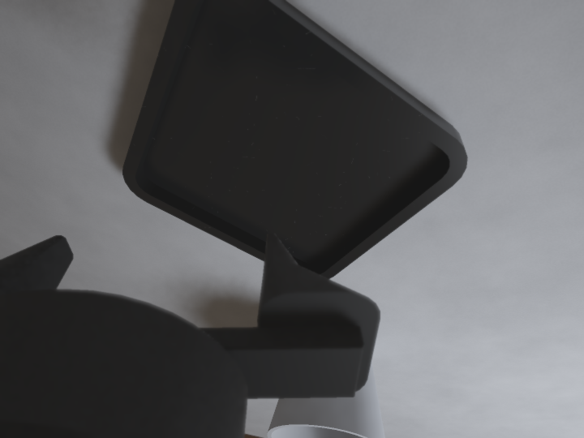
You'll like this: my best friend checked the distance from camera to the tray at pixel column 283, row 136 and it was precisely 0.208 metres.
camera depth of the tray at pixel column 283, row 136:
0.208 metres
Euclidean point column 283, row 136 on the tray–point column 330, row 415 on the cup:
0.217 metres
